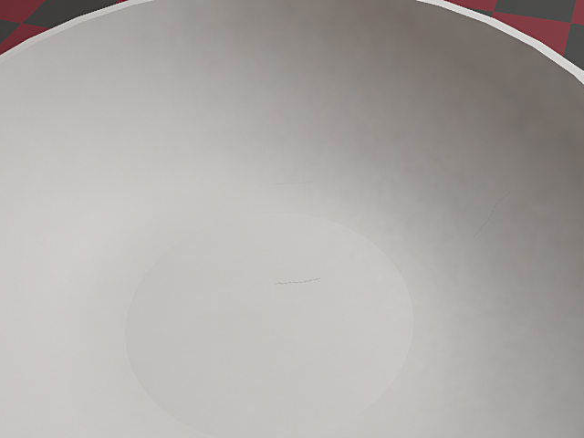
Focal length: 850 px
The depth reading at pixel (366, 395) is 19.3 cm.
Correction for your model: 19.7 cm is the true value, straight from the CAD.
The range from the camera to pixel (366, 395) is 19.7 cm.
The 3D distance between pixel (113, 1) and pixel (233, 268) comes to 15.3 cm.
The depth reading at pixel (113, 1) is 33.2 cm.
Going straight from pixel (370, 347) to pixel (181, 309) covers 4.9 cm.
